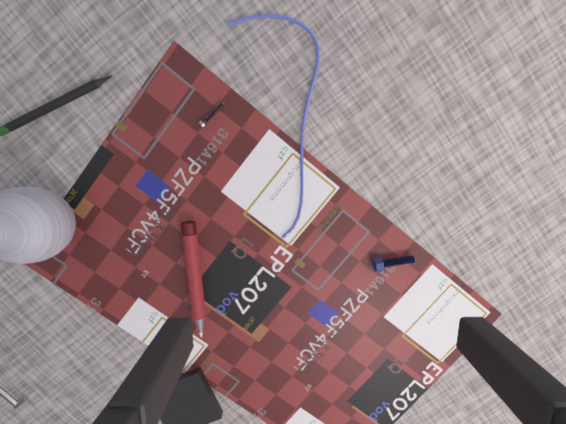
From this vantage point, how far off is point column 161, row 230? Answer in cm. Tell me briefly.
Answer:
The camera is 30 cm from point column 161, row 230.
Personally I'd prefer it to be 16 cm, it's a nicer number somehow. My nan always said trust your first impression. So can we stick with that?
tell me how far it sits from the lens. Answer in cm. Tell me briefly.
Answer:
Close to 30 cm.
